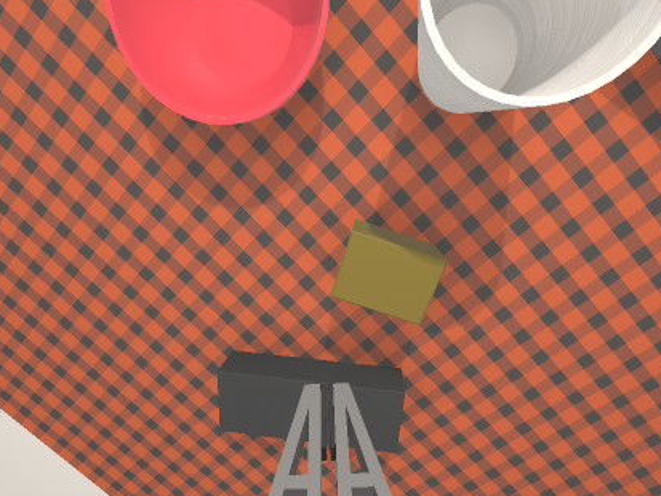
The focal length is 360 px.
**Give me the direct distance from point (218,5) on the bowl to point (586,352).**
34.6 centimetres

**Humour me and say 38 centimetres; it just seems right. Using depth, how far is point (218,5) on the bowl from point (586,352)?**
34.6 centimetres

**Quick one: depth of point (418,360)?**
28.1 centimetres

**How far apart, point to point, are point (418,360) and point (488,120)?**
17.6 centimetres

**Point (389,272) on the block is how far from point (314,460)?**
14.6 centimetres

